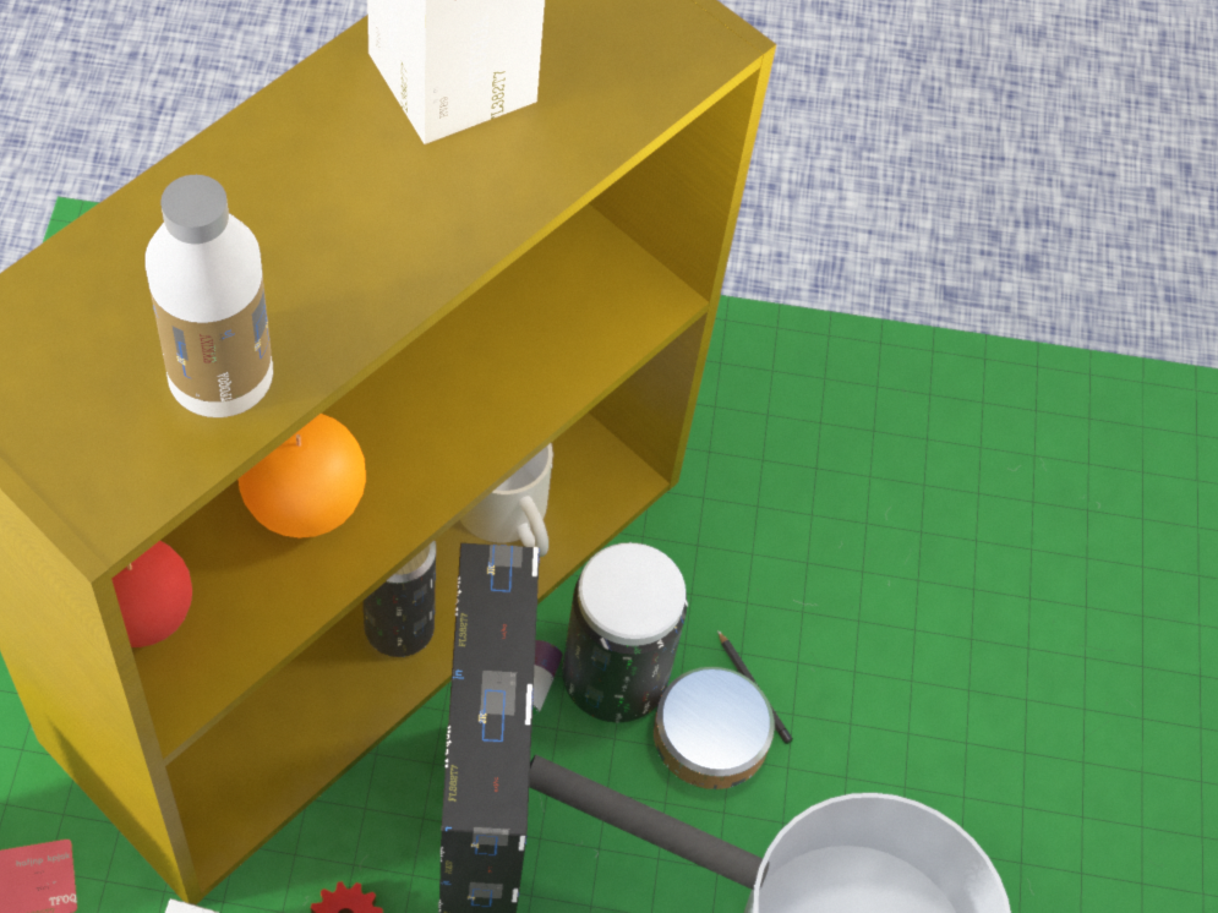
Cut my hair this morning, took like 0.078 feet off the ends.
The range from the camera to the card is 4.8 feet.
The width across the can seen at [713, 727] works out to 0.3 feet.
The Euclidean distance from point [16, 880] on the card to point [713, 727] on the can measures 1.7 feet.
